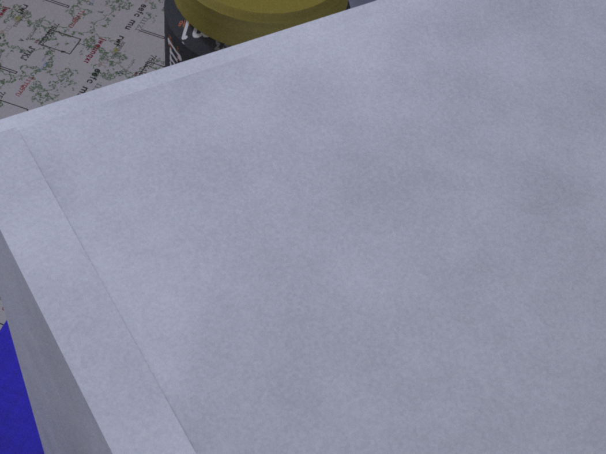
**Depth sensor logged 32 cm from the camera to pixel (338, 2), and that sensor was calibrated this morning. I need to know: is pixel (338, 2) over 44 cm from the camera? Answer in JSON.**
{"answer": false}

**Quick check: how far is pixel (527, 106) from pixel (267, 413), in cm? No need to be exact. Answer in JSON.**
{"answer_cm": 10}

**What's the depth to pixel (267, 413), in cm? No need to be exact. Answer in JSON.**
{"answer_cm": 17}

